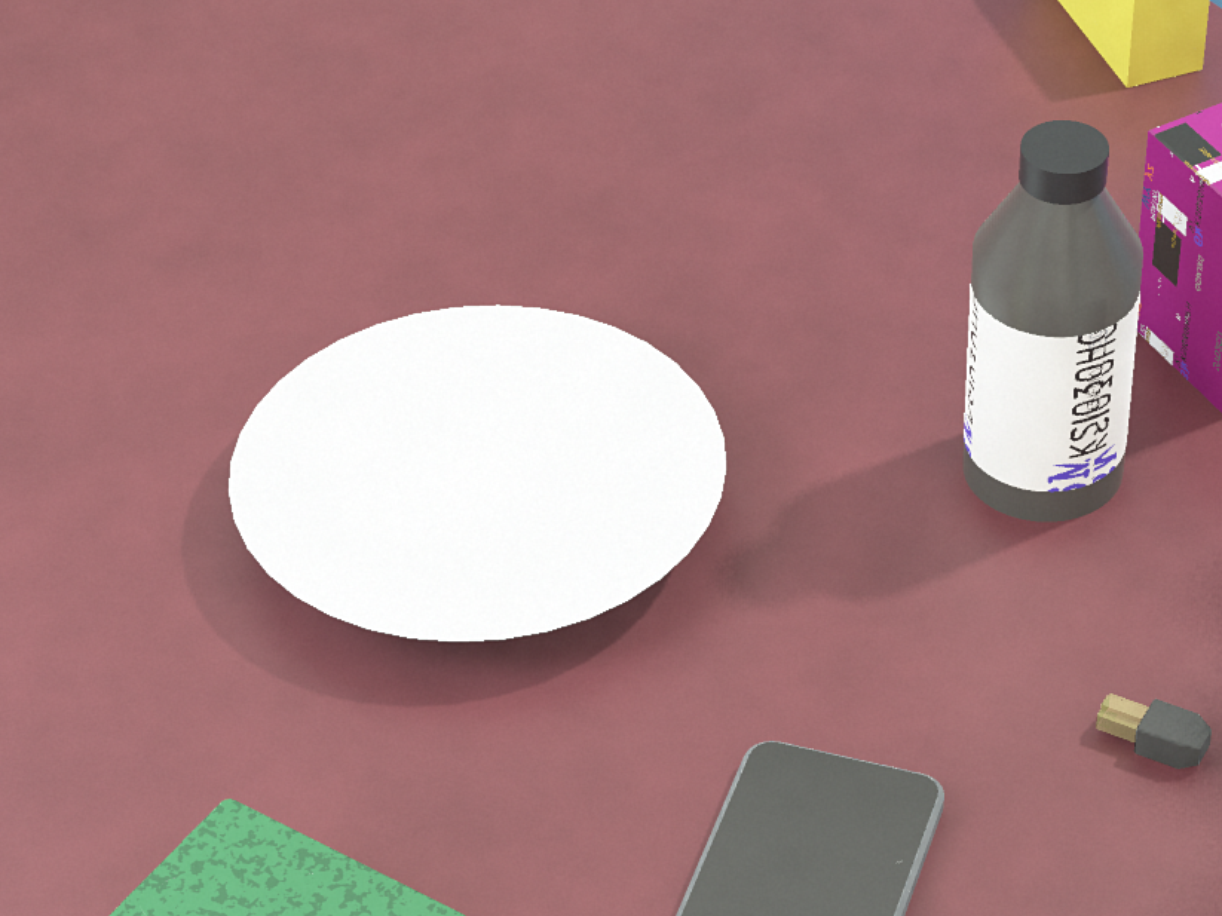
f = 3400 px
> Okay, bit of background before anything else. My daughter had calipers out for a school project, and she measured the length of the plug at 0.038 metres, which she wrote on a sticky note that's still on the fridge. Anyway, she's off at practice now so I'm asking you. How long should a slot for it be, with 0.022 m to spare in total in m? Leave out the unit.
0.06
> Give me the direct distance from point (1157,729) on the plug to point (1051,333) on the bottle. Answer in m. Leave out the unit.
0.14
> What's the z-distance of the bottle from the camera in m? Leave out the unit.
1.157
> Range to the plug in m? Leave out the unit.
1.128
